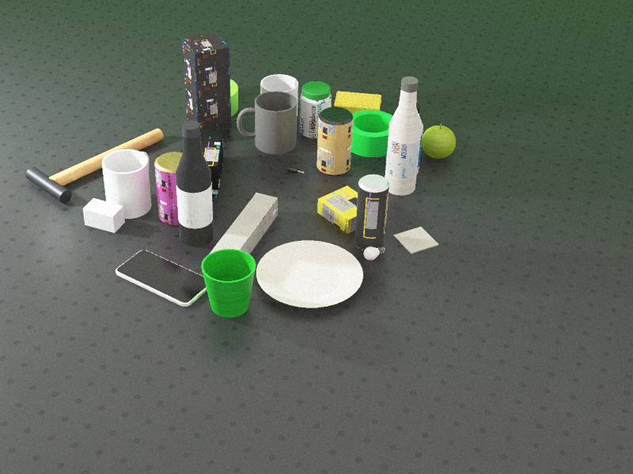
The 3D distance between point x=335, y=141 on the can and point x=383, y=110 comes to 0.3 m.
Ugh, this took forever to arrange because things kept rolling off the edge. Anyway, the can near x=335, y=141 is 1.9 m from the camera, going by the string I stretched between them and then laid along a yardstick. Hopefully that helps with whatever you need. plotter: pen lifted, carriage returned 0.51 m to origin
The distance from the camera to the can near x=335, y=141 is 1.9 m.
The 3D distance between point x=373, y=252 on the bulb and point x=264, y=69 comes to 0.74 m.
